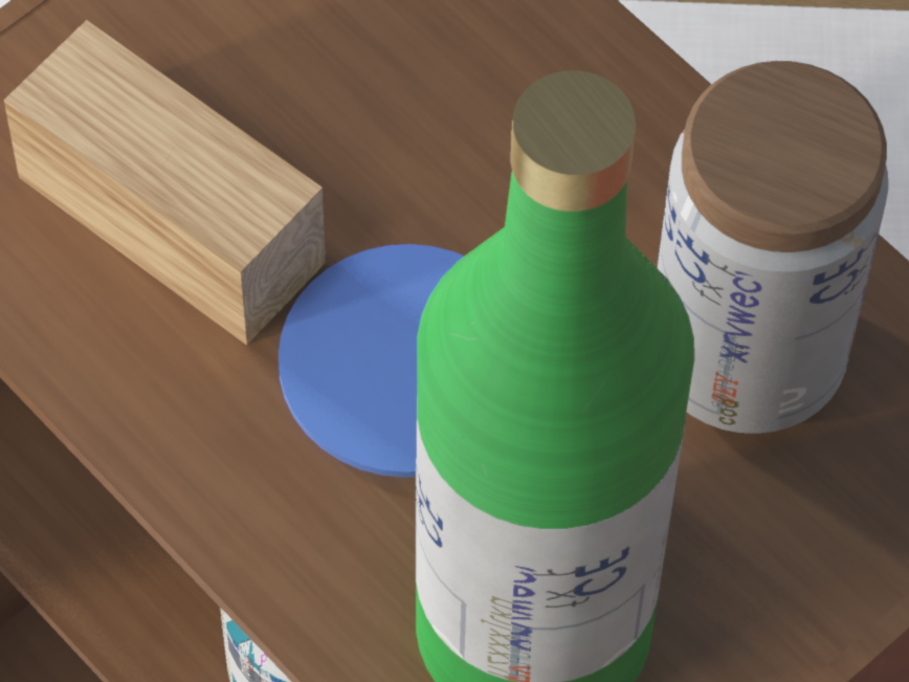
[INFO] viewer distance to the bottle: 90.6 centimetres.
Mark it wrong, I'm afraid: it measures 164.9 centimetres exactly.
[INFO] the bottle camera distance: 164.9 centimetres.
